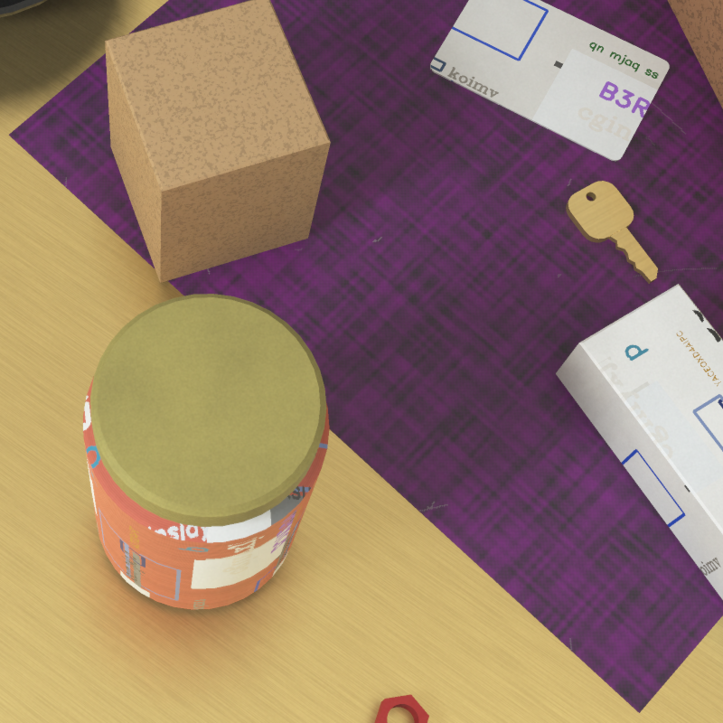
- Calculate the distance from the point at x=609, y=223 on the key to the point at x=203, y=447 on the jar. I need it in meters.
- 0.243 m
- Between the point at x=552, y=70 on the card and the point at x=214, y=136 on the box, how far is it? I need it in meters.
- 0.179 m
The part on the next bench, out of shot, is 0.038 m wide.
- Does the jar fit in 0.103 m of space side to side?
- Yes
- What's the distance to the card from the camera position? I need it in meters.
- 0.586 m
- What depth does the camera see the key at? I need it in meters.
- 0.559 m
